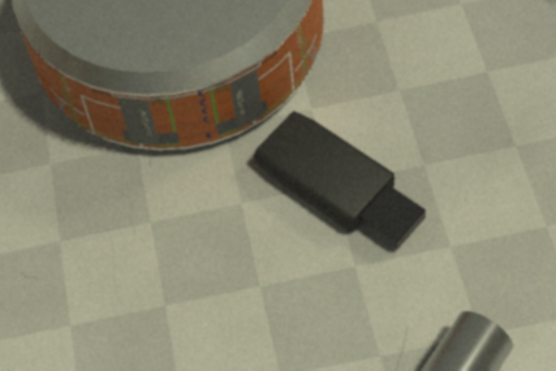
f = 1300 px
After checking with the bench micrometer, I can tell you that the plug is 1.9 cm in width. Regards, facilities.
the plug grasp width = 1.9 cm
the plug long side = 4.5 cm
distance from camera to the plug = 33.2 cm
